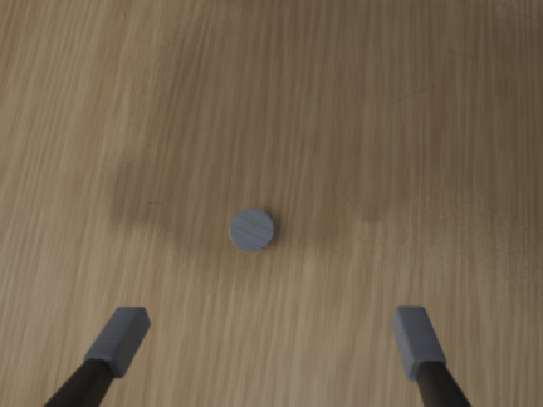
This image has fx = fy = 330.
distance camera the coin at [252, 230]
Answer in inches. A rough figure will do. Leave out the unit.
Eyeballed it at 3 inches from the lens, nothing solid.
5

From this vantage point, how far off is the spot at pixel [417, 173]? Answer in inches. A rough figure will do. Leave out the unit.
5

